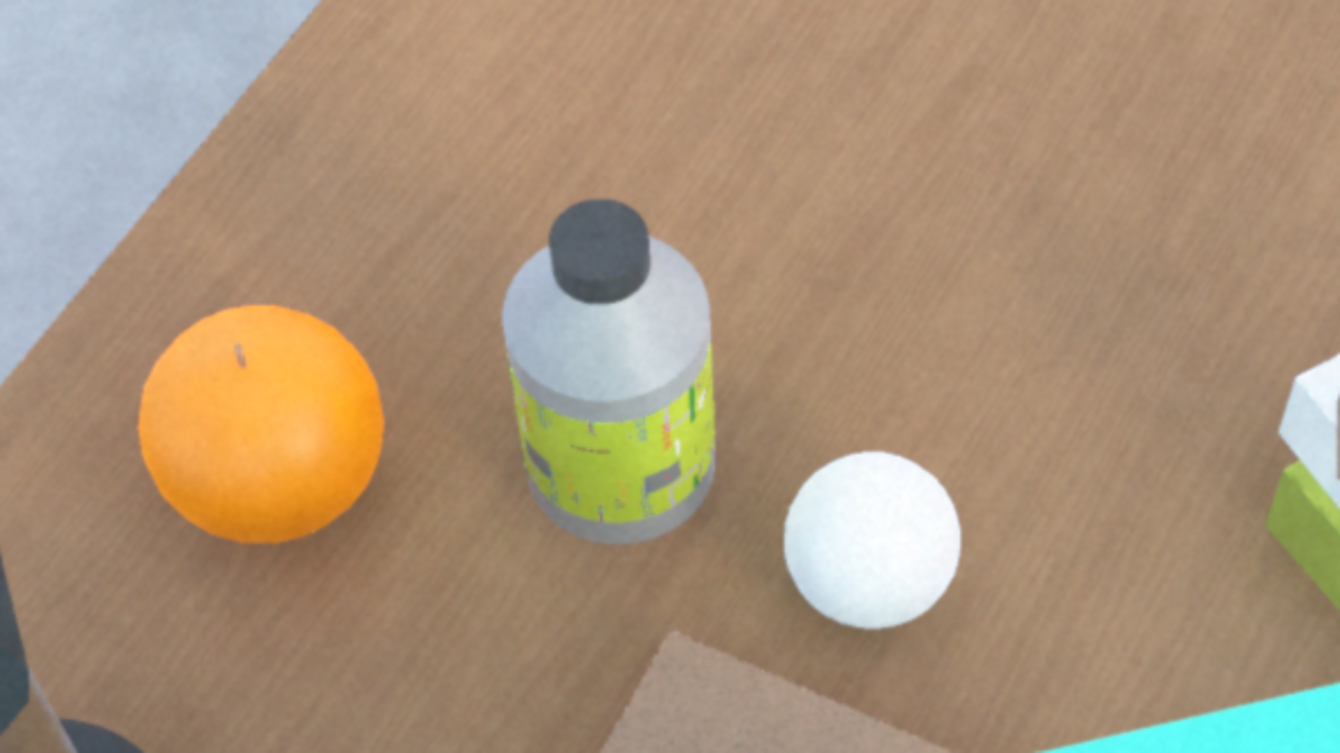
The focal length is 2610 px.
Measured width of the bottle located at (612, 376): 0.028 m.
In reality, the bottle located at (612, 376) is 0.028 m wide.
